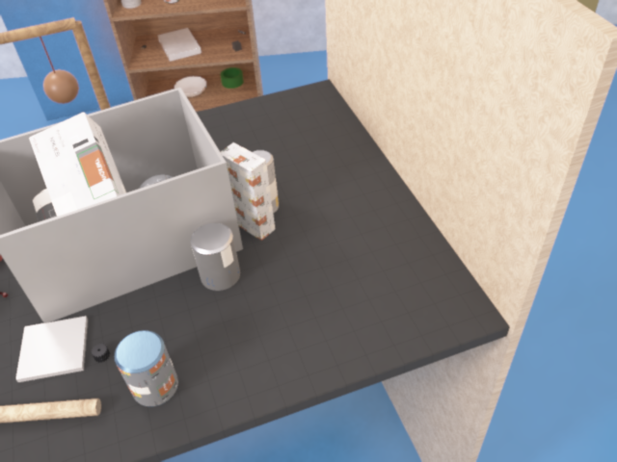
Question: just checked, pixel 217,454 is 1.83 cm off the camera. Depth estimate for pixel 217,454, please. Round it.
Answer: That 1.83 cm doesn't fit this picture. I'd estimate 1.83 m.

